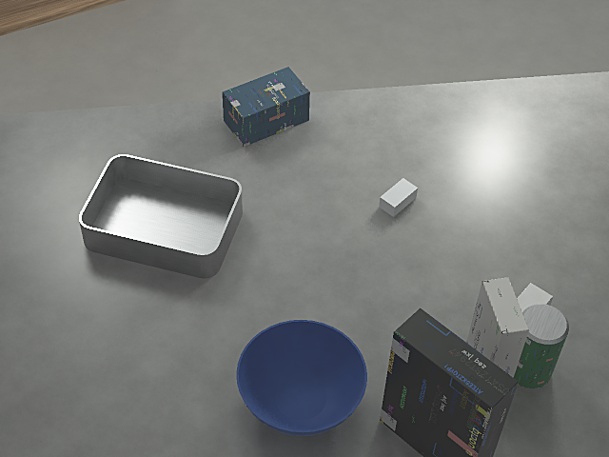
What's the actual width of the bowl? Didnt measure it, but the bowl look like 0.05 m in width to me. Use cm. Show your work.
Distance from the camera ≈ 147.7 cm
Edges: (258, 333), (344, 419)
Size in pixels = √((344 - 258)² + (419 - 333)²) = 122 px
Focal length ≈ 1070 px
Real size = distance from the camera × size in pixels / focal length = 147.7 × 122 / 1070 = 16.8 cm
